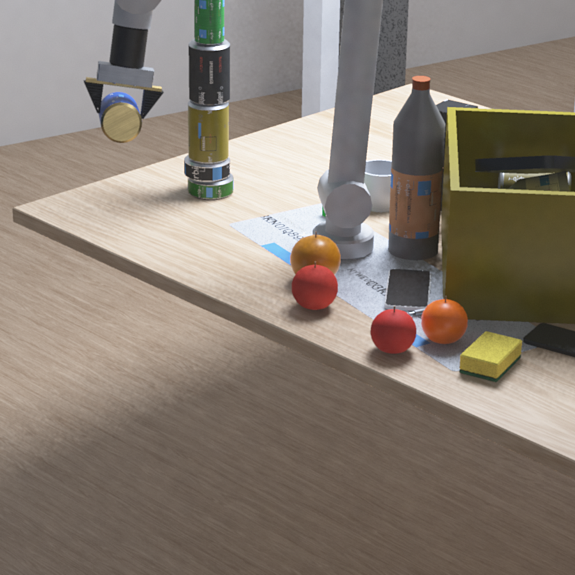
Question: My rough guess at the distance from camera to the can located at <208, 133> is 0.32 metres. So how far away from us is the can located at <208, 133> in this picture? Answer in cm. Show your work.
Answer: Real size ≈ 10.8 cm
Opposite edges: (208, 106), (208, 163)
Apparent size = 163 - 106 = 57 px
Focal length ≈ 1740 px
Distance = focal length * real size / apparent size = 1740 * 10.8 / 57 = 329.7 cm
